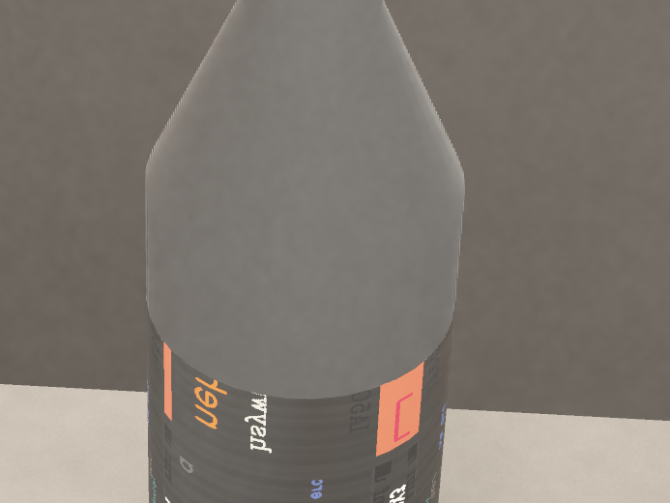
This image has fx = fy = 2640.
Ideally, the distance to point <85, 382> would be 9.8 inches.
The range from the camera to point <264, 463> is 25 inches.
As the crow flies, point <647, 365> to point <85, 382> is 10.1 inches.
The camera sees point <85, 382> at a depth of 47.9 inches.
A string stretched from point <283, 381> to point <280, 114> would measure 2.7 inches.
